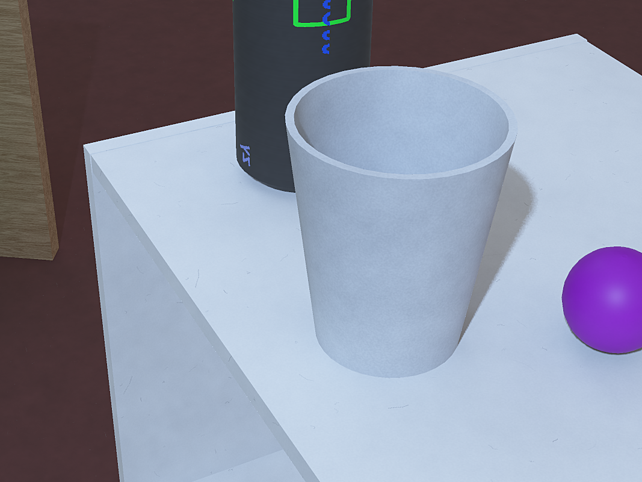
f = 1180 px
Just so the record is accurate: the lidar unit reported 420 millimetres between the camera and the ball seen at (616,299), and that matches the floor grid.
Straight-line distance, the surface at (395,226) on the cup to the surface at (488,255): 123 millimetres.
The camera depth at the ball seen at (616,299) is 420 millimetres.
